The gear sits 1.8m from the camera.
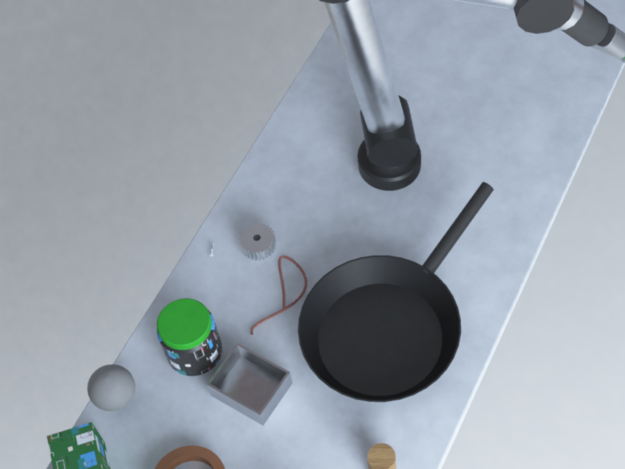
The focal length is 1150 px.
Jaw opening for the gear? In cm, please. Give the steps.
Distance from the camera = 180.0 cm (from the question)
Edges: (239, 245), (274, 238)
Apparent size = sqrt((274 - 239)^2 + (245 - 238)^2) = 36 px
Real size = distance from the camera * apparent size / focal length = 180.0 * 36 / 1150 = 5.6 cm
